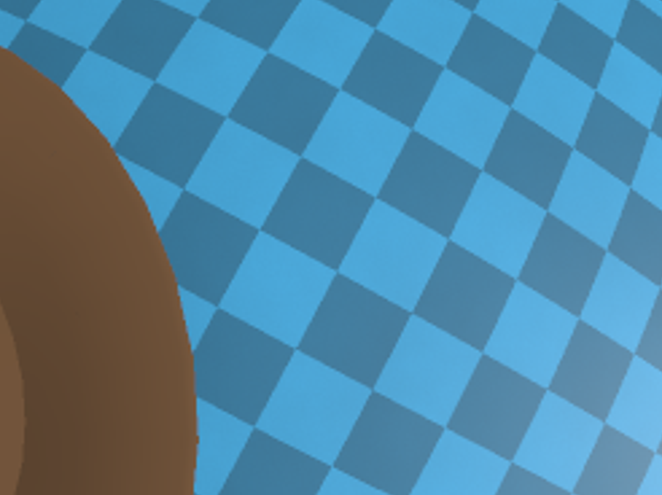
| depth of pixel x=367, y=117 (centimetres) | 18 |
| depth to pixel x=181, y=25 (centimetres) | 17.6 |
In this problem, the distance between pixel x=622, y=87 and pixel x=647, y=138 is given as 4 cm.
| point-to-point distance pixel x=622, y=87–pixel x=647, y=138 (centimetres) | 4 |
